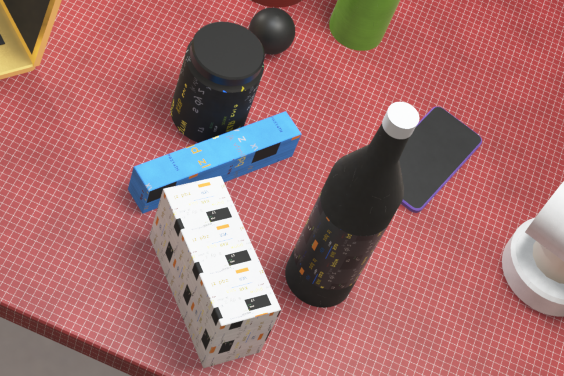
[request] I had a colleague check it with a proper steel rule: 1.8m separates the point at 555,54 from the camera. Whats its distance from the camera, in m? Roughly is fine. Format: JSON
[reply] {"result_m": 1.8}
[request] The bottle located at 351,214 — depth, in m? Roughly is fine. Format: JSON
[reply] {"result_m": 1.3}
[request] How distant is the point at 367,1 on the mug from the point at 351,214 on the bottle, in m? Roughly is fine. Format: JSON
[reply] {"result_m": 0.4}
